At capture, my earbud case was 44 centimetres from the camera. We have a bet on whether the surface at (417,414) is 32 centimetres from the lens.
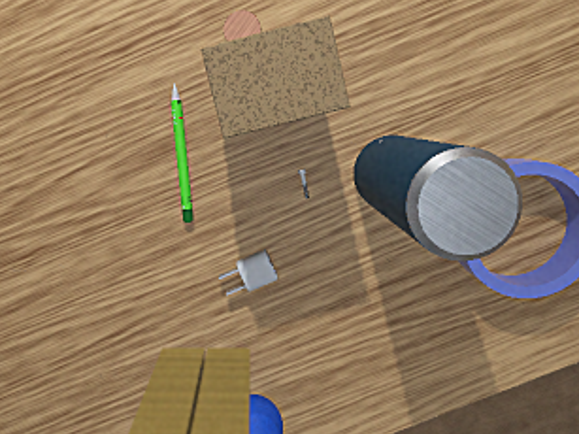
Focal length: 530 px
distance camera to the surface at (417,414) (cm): 42
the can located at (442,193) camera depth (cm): 24
